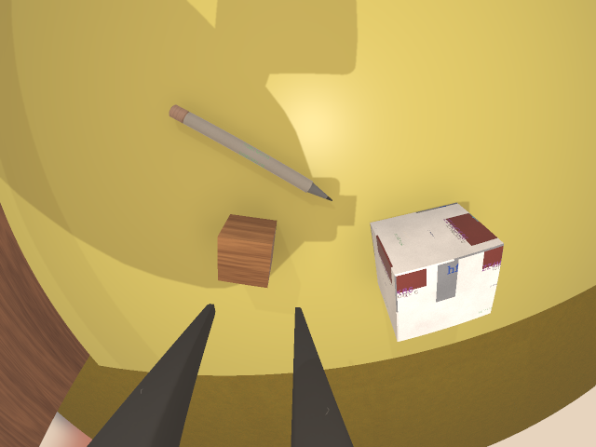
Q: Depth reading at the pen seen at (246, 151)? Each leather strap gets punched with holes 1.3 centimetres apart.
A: Roughly 17.8 centimetres
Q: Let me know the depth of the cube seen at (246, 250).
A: Roughly 18 centimetres
